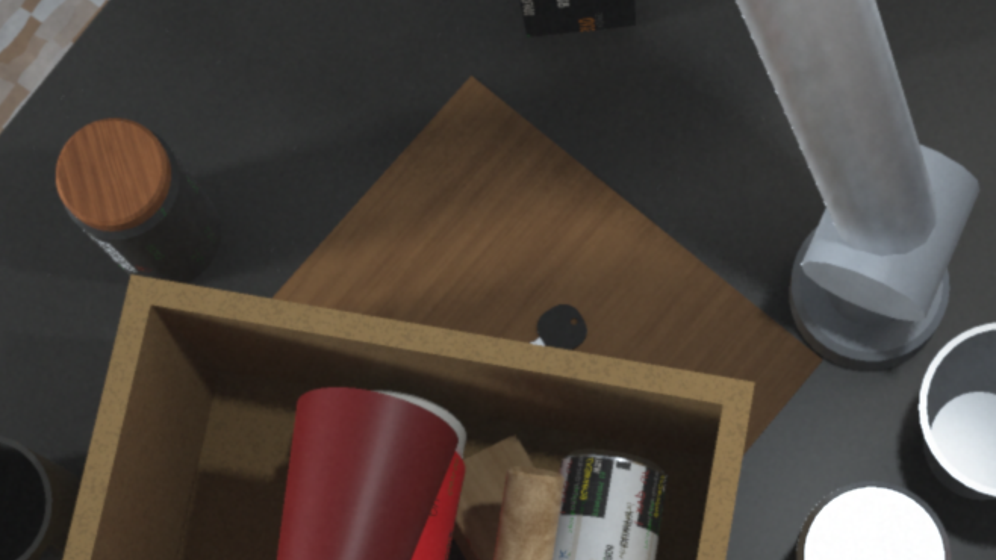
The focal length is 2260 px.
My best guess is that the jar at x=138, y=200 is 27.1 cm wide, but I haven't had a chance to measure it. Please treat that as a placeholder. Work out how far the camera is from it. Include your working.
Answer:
Real span ≈ 5.8 cm
Endpoints: (97, 244), (180, 162)
Span in the image = √((180 - 97)² + (244 - 162)²) = 117 px
Distance = focal length · real span / span in the image = 2260 · 5.8 / 117 = 112.0 cm
